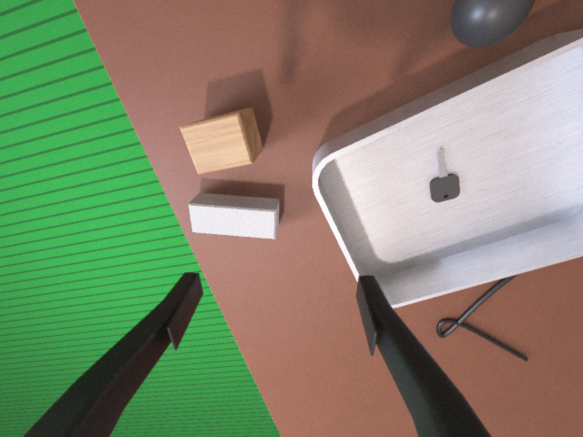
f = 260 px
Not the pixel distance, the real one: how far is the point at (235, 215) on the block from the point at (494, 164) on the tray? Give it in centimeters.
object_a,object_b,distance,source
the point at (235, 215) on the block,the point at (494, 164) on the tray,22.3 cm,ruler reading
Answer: 22.3 centimetres
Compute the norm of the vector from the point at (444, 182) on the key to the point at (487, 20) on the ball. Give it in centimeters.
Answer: about 11.3 centimetres
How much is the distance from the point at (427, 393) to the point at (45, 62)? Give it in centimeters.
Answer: about 146.5 centimetres
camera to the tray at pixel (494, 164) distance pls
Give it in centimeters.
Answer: about 21.9 centimetres
